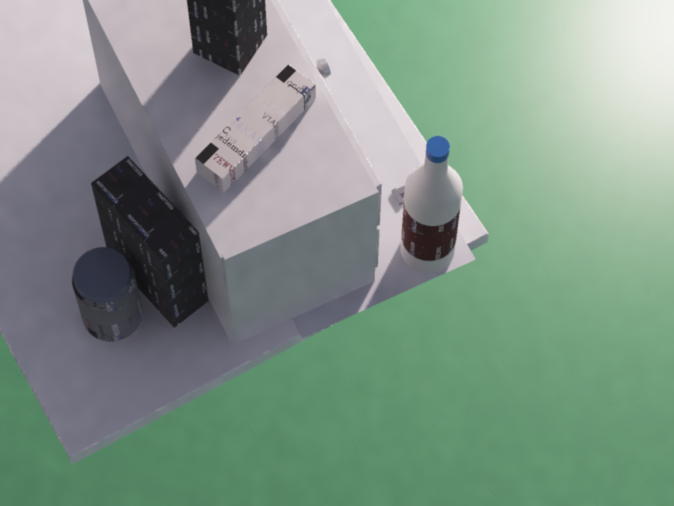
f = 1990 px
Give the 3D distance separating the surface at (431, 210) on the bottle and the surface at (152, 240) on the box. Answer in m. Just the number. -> 0.36
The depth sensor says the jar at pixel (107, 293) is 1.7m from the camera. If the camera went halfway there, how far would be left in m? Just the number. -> 0.85
